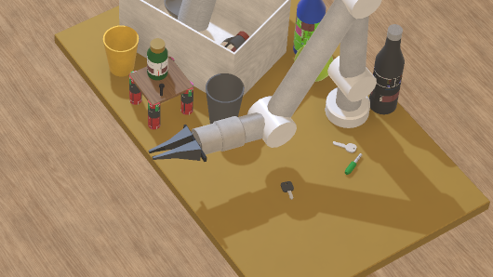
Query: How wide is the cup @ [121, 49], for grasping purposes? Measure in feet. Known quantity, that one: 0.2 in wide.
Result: That 0.2 in doesn't fit this picture. I'd estimate 0.2 ft.
